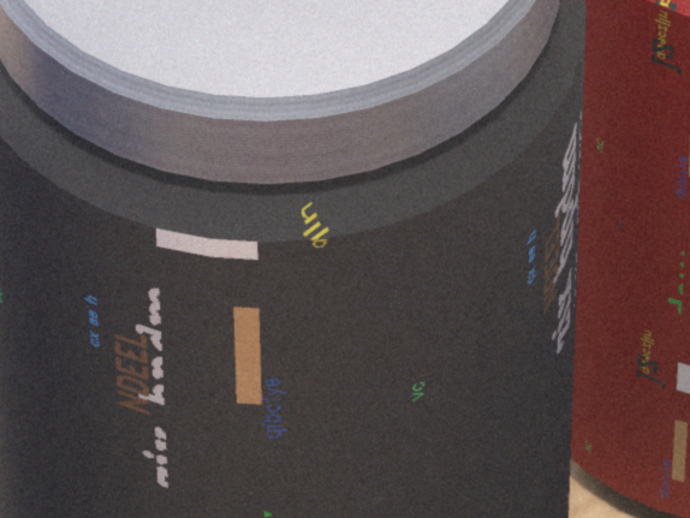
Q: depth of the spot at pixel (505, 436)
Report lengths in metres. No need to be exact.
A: 0.73 m
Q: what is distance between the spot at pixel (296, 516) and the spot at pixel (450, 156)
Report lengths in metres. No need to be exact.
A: 0.06 m
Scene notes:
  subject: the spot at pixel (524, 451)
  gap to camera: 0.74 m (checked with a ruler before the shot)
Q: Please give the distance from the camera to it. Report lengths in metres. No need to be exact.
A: 0.74 m
